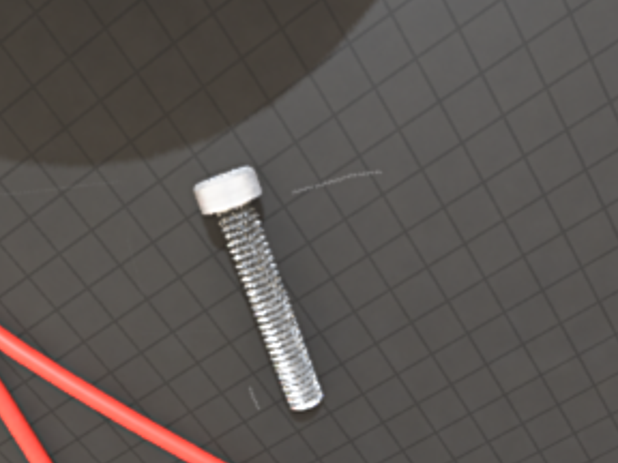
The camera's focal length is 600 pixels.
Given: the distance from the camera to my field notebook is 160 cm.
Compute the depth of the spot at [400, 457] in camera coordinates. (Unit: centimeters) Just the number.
13.7
